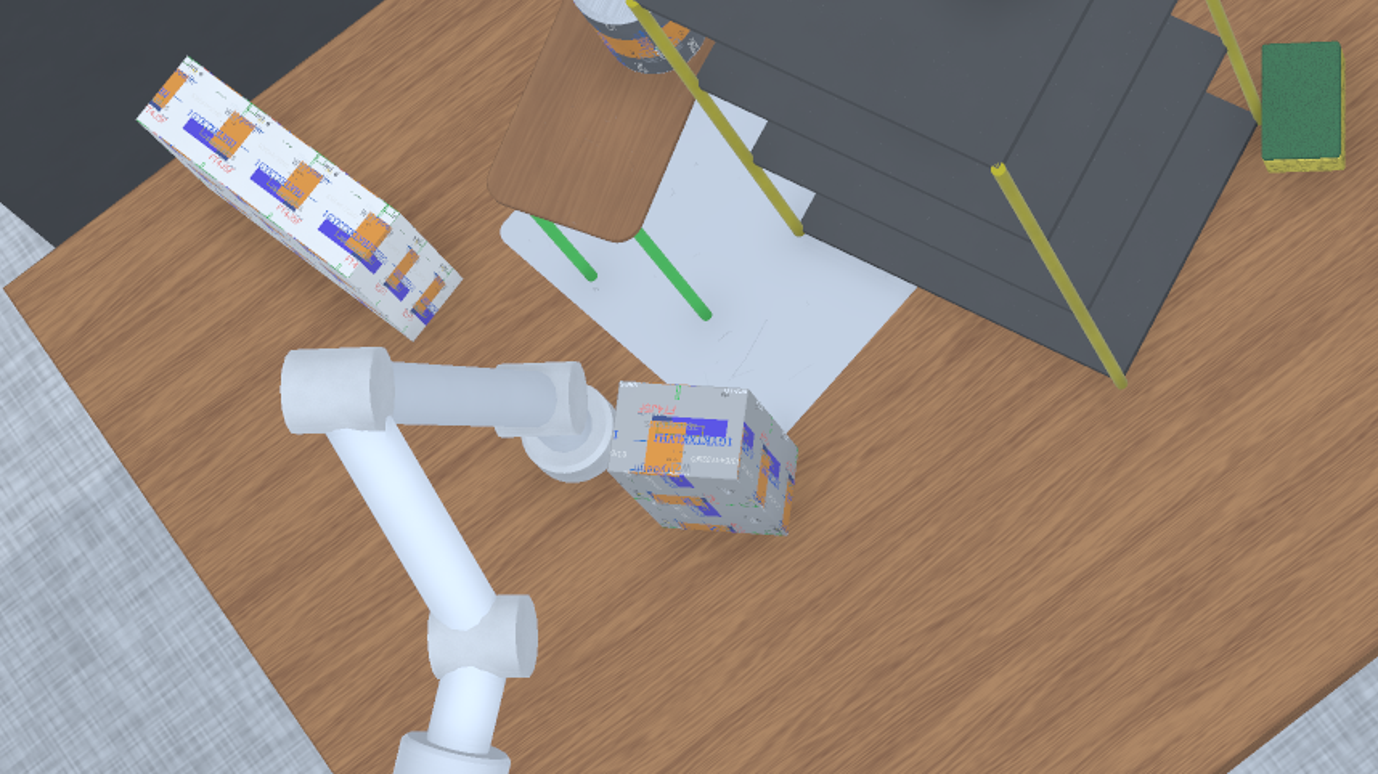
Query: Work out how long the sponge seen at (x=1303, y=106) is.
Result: The span of the sponge seen at (x=1303, y=106) along its longest direction is 9 cm.
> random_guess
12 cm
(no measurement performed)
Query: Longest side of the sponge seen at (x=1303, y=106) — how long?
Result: The true length of the sponge seen at (x=1303, y=106), not its pixel size, is 9 cm.
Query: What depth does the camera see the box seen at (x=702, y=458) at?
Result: The distance from the camera to the box seen at (x=702, y=458) is 338 cm.
